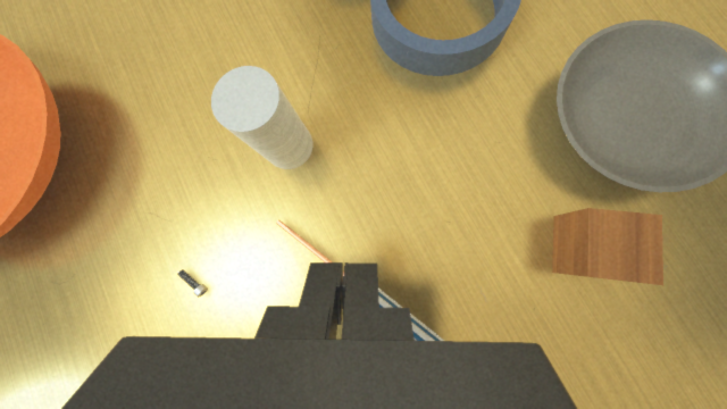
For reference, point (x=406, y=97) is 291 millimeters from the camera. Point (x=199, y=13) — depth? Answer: Point (x=199, y=13) sits 323 millimeters from the camera.
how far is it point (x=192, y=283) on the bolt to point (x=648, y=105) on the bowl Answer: In the real scene, point (x=192, y=283) on the bolt and point (x=648, y=105) on the bowl are separated by 416 millimeters, point to point.
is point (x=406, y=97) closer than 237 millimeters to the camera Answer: No.
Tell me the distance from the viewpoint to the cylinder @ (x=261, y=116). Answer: The depth at the cylinder @ (x=261, y=116) is 200 millimeters.
